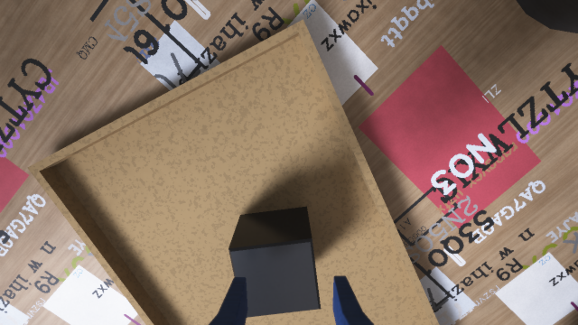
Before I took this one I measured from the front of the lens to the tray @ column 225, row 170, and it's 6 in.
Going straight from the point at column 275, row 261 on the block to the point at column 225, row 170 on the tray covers 2 in.
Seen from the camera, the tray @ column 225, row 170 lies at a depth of 6 in.
